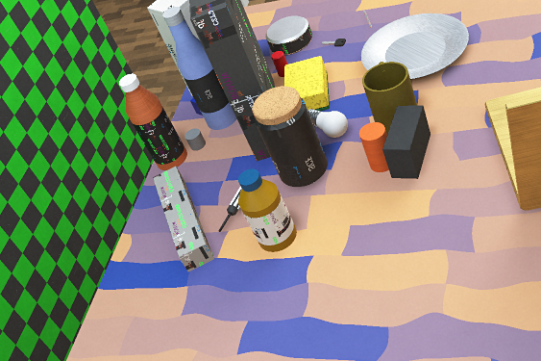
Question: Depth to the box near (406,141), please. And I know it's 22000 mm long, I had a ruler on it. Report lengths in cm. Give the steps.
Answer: 22000 mm can't be right, so I'll go by the picture.
Real span ~ 10.7 cm
Endpoints: (396, 178), (416, 106)
Span in the image = sqrt((416 - 396)**2 + (178 - 106)**2) = 75 px
Focal length ~ 740 px
Depth = focal length * real span / span in the image = 740 * 10.7 / 75 = 105.6 cm
